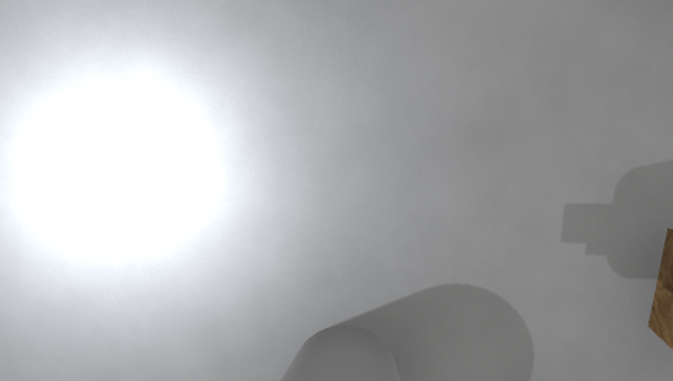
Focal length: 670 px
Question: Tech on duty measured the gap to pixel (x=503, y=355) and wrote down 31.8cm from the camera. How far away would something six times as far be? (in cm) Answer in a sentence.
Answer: That comes to 190.8cm.

